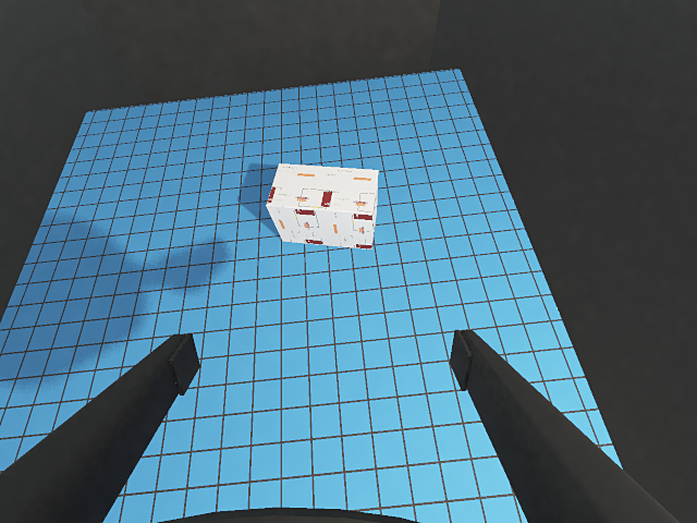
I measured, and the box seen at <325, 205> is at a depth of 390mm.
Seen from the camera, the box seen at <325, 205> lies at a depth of 390mm.
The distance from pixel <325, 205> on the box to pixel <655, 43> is 2973mm.
